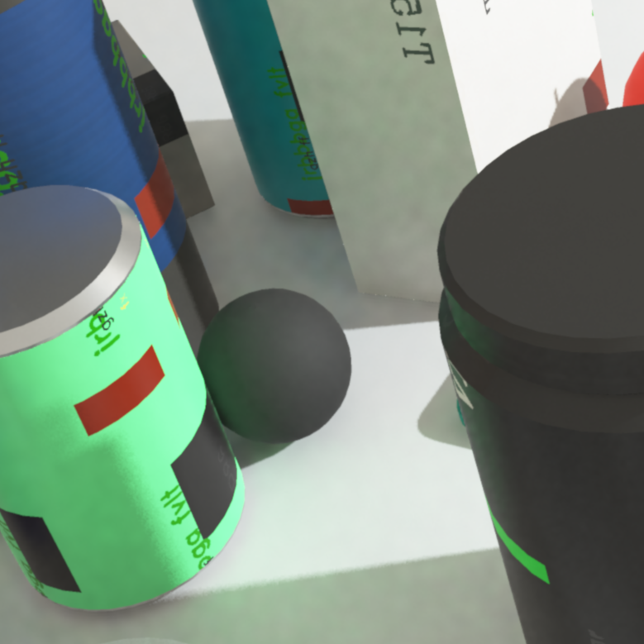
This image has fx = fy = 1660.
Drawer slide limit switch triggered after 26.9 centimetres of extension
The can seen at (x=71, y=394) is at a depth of 44 centimetres.
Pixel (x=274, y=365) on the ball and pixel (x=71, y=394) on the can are 8.1 centimetres apart.
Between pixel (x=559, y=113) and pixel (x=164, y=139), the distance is 15.1 centimetres.
